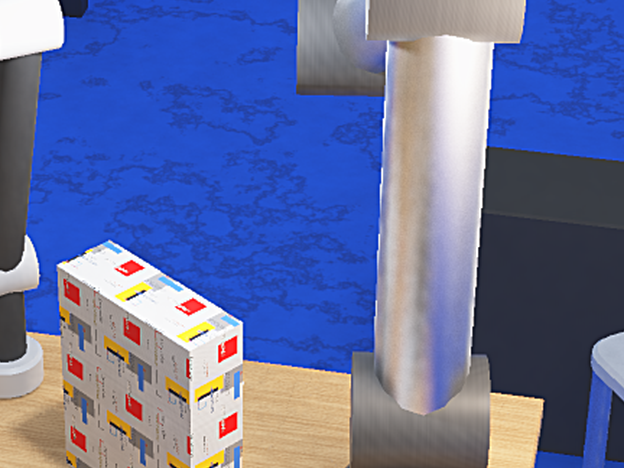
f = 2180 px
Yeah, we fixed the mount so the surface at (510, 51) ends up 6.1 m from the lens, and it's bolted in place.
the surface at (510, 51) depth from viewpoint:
6.1 m.
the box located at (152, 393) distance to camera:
2.53 m.
